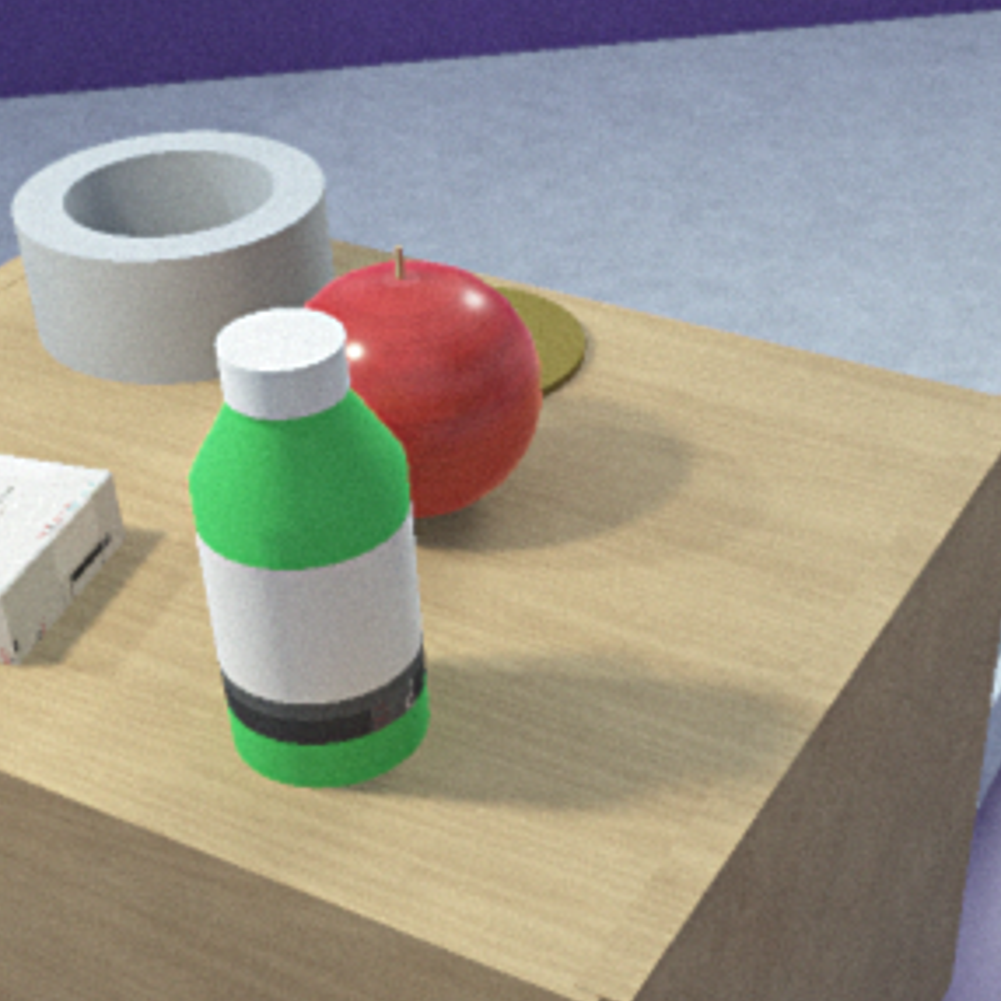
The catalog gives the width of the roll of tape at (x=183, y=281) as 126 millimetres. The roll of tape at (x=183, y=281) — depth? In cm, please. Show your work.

Actual span ≈ 12.6 cm (from the question)
Edge pixels: (29, 279), (327, 236)
Apparent span = √((327 - 29)² + (279 - 236)²) = 301 px
Focal length ≈ 1860 px
Distance = focal length · actual span / apparent span = 1860 · 12.6 / 301 = 77.9 cm
